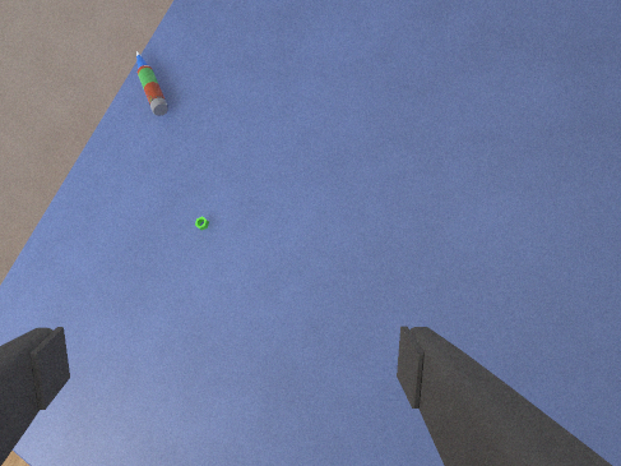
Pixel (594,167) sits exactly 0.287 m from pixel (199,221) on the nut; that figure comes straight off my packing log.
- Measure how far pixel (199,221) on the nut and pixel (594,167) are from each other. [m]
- 0.287 m
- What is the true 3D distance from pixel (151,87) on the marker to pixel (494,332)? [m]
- 0.368 m
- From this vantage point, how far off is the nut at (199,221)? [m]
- 0.392 m
